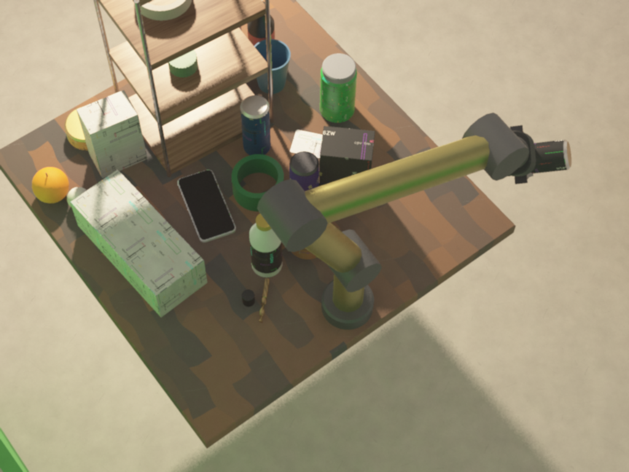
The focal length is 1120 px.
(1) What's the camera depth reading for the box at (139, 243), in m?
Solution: 2 m.
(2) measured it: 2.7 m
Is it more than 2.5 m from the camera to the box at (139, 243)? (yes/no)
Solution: Yes.
